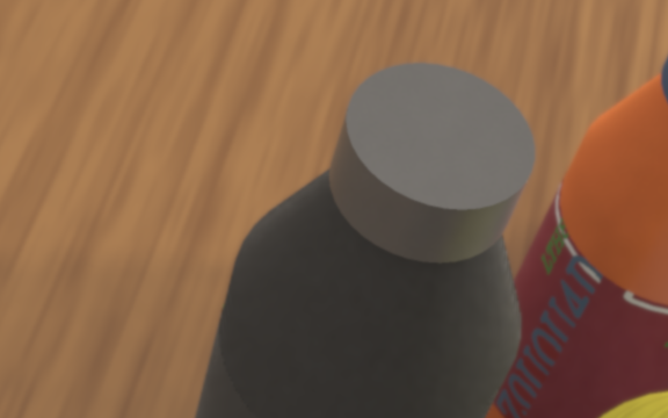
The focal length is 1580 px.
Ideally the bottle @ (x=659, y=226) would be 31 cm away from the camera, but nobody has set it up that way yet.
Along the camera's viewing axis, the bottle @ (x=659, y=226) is 30.7 cm out.
